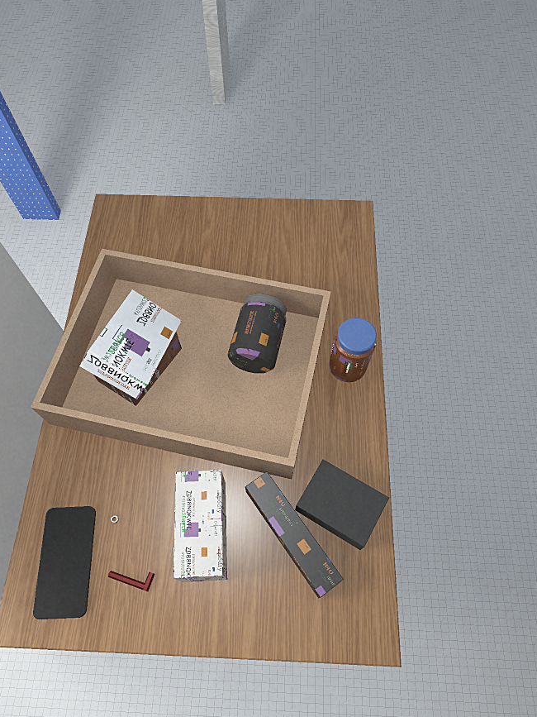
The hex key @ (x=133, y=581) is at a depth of 737 mm.
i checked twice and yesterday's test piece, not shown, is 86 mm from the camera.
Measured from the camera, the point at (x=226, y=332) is 922 mm away.
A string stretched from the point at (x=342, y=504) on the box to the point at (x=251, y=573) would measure 162 mm.
